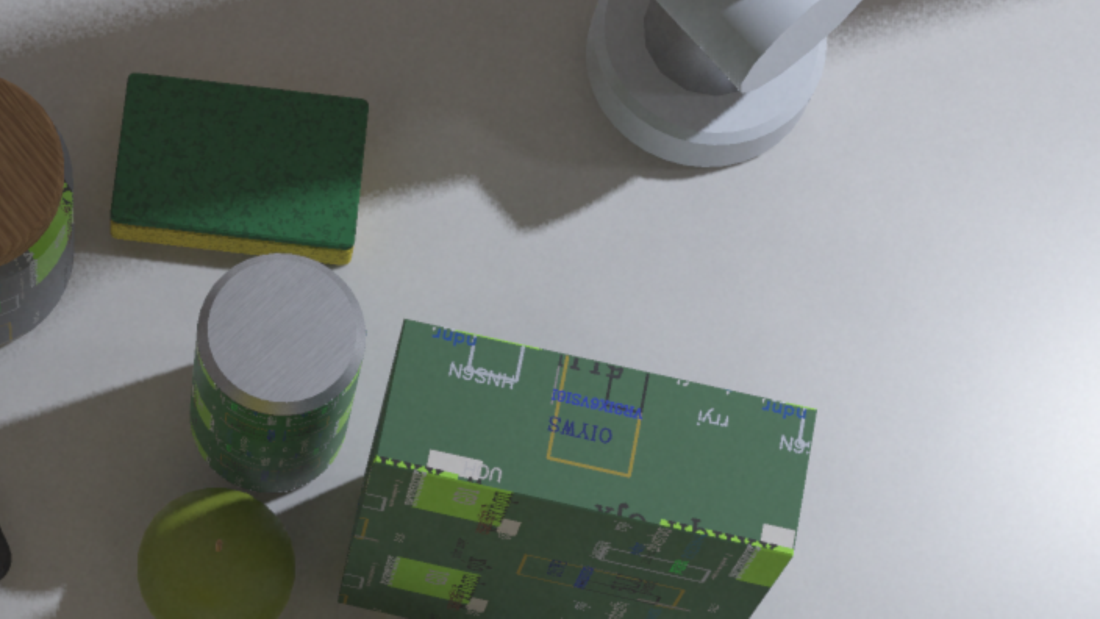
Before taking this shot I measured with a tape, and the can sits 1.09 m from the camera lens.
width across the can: 0.05 m
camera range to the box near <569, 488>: 1.01 m
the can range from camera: 1.09 m
